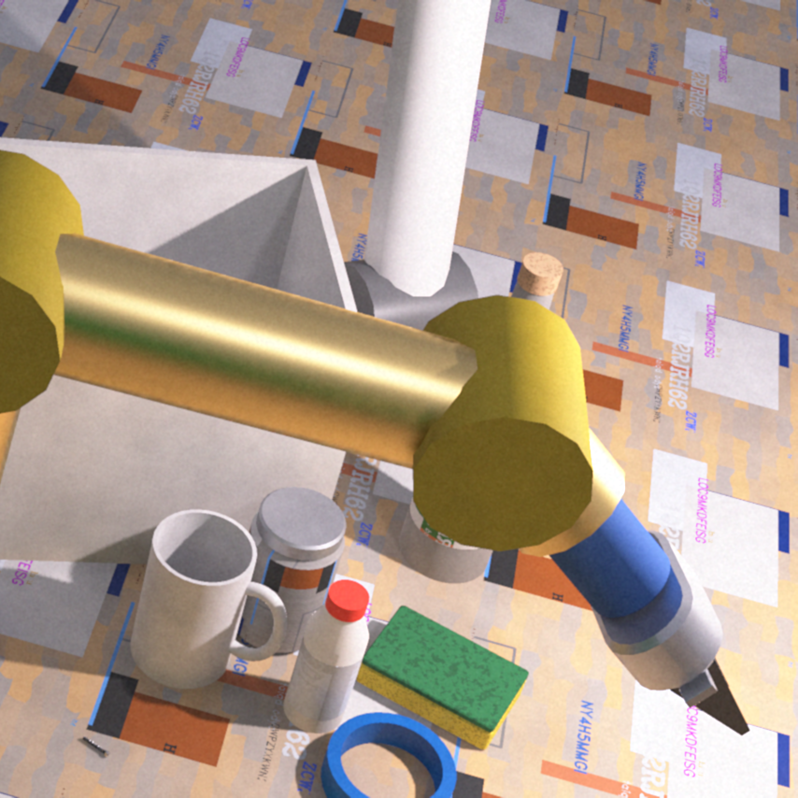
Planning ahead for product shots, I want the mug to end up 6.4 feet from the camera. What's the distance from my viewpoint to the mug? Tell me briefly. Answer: Close to 4.9 feet.
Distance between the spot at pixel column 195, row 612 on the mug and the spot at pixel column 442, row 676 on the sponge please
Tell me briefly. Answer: 0.7 feet or so.
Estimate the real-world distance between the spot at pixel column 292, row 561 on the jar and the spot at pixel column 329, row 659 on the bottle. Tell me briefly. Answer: Just about 0.3 feet.
